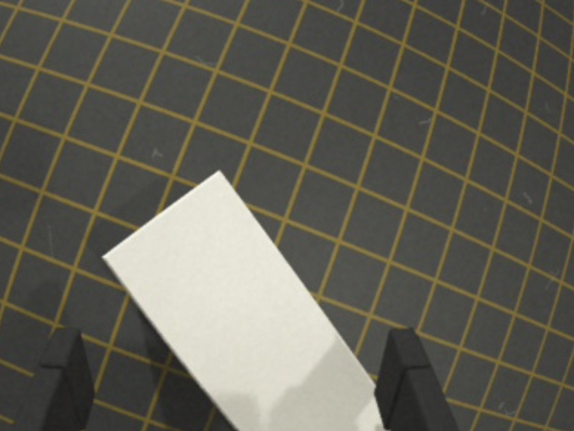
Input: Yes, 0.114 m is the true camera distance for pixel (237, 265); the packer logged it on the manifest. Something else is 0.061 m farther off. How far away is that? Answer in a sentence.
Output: That comes to 0.175 m.
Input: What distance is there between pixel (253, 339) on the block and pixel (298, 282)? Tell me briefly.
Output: 0.017 m
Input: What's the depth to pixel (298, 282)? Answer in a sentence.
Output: It's 0.116 m away.
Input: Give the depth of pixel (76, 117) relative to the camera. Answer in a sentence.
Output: The depth is 0.15 m.
